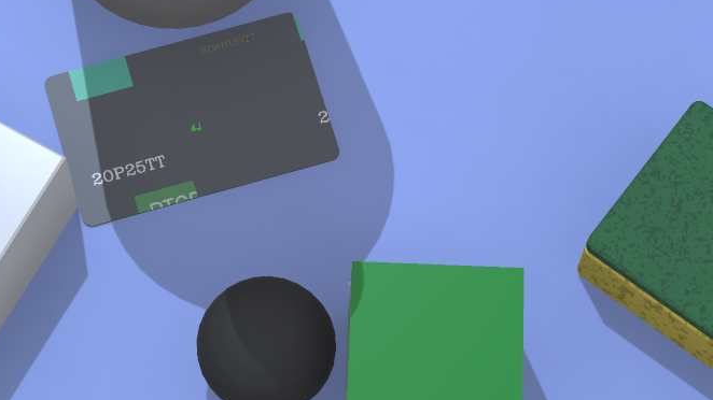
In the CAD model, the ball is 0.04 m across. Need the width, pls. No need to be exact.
0.04 m
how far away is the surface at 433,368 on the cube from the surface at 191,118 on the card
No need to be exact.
0.13 m
